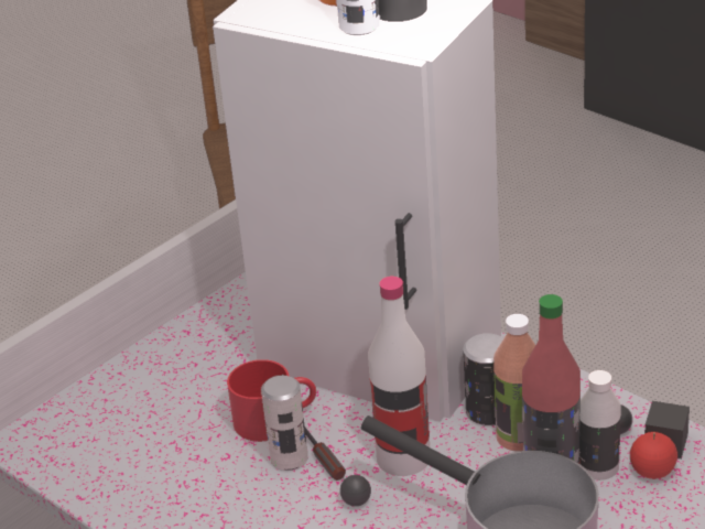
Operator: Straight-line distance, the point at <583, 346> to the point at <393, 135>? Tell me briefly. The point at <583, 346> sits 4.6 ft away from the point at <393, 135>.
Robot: Based on your figure, 4.6 ft.
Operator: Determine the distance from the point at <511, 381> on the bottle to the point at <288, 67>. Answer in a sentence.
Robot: It comes to 1.3 ft.
